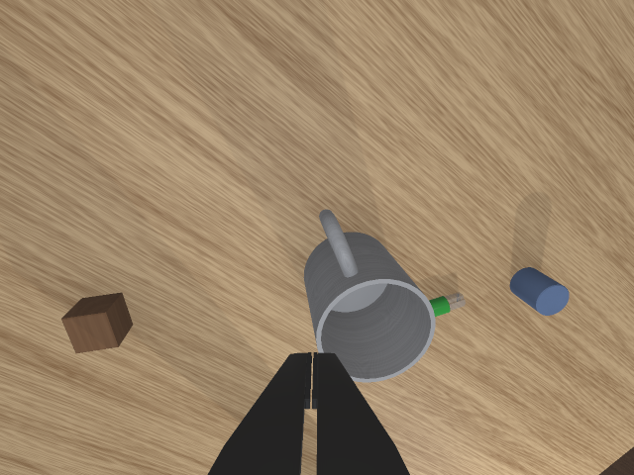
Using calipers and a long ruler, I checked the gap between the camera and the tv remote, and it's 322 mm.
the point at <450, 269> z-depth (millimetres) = 307
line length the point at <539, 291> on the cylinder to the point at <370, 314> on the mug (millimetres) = 141
